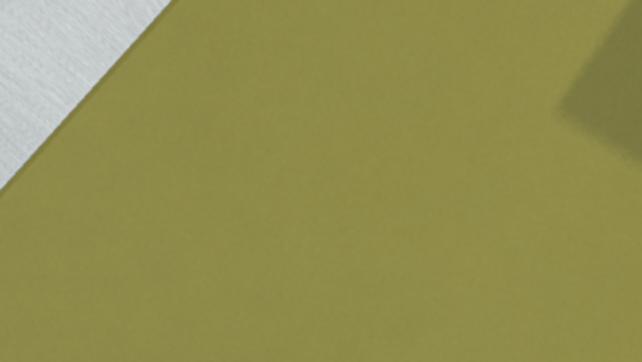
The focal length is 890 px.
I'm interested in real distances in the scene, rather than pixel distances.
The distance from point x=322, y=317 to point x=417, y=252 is 4 centimetres.
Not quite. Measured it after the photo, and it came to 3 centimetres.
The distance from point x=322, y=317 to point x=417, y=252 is 3 centimetres.
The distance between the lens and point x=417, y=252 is 22 centimetres.
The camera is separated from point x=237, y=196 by 22 centimetres.
